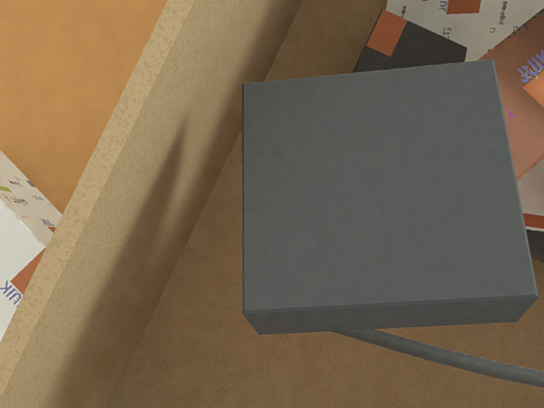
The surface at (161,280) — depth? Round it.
35 centimetres
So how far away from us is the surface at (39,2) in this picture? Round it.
40 centimetres
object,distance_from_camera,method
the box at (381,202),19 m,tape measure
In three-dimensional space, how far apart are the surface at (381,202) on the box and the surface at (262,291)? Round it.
4 centimetres
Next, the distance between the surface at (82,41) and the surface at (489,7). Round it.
24 centimetres
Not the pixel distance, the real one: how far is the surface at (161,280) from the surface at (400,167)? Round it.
20 centimetres
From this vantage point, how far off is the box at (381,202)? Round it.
19 m can't be right. It looks like about 19 centimetres.
